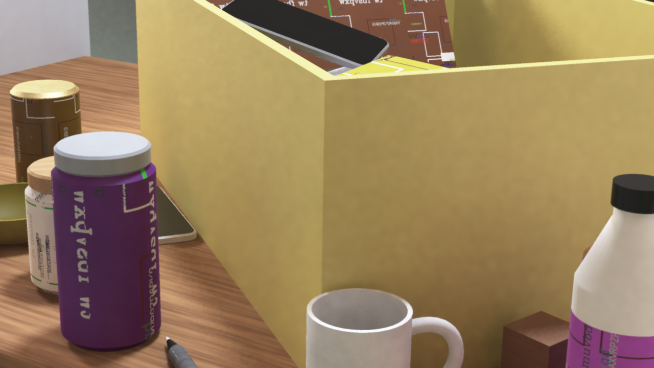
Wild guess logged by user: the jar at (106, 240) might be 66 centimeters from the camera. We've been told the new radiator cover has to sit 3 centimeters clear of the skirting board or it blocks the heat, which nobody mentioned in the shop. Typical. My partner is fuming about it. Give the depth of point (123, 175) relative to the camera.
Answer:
78 centimeters.
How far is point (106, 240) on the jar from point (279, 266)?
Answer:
13 centimeters.
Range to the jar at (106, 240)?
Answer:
79 centimeters.
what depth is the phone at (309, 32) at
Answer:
106 centimeters.
